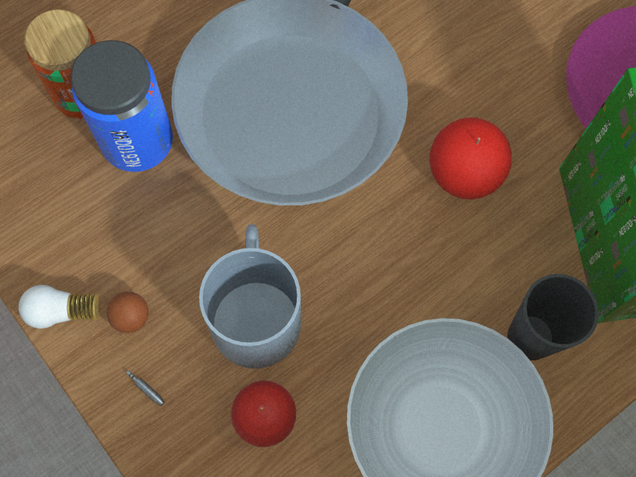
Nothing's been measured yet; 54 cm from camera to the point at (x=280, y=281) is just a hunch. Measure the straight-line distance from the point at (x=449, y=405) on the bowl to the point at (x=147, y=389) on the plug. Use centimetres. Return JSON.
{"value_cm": 28.8}
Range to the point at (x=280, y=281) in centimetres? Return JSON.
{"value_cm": 87.8}
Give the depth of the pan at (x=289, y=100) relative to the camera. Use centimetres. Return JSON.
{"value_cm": 97.6}
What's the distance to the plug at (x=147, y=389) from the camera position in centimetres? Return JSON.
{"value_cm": 87.4}
